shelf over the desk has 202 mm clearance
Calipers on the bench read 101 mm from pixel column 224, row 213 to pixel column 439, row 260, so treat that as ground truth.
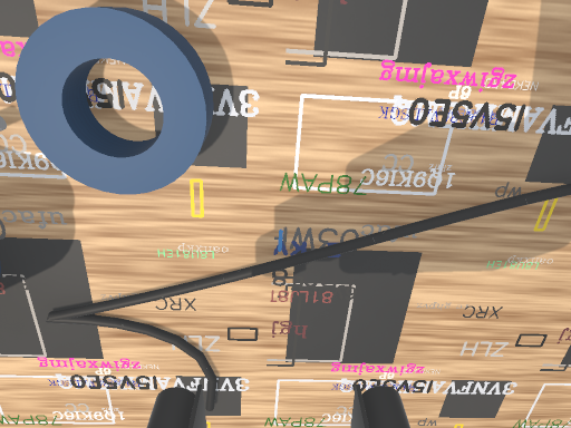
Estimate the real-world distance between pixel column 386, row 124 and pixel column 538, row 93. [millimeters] Straight line: 58mm.
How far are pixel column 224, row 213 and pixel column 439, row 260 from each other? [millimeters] 101mm, going by the figure you gave.
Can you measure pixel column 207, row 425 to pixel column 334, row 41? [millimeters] 215mm
